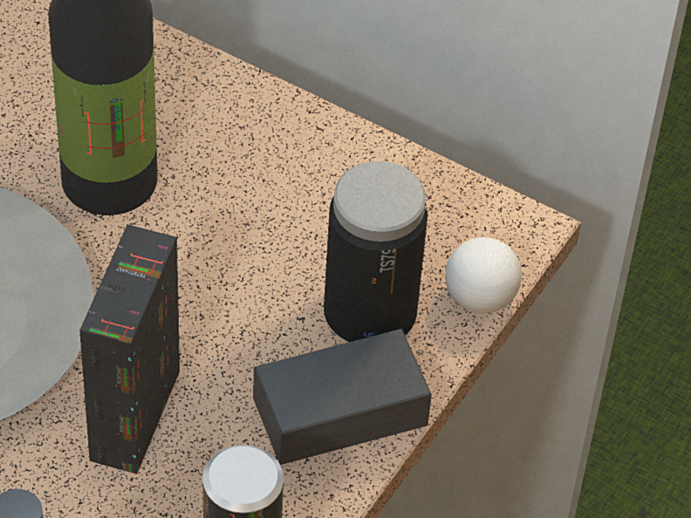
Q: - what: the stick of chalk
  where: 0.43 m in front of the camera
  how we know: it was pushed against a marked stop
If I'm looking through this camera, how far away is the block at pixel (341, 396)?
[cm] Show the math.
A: True size ≈ 12.0 cm
Endpoints: (261, 417), (422, 374)
Size in pixels = √((422 - 261)² + (417 - 374)²) = 167 px
Focal length ≈ 2480 px
Depth = focal length · true size / size in pixels = 2480 · 12.0 / 167 = 178.2 cm
